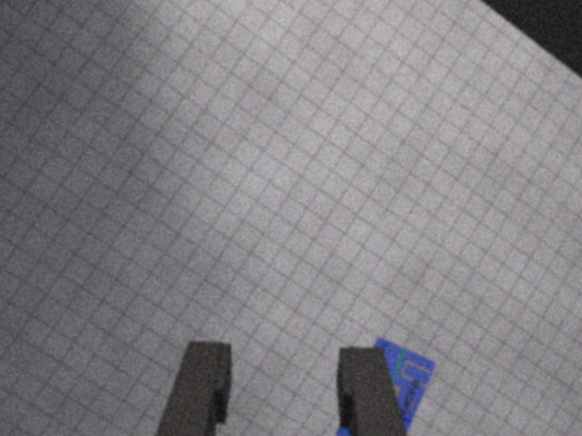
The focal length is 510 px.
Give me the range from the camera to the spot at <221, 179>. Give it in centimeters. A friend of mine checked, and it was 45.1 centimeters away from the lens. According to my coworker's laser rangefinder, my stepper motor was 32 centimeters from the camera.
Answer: Depth: 45.1 centimeters.
